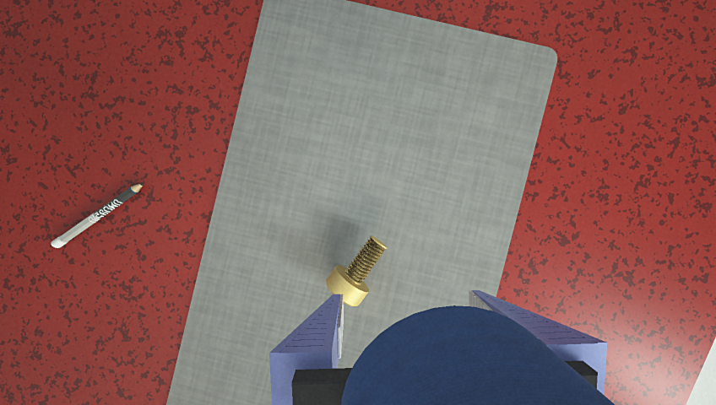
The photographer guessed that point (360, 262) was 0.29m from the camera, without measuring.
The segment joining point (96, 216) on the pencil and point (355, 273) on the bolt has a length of 0.21m.
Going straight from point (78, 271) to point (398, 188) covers 0.27m.
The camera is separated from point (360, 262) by 0.19m.
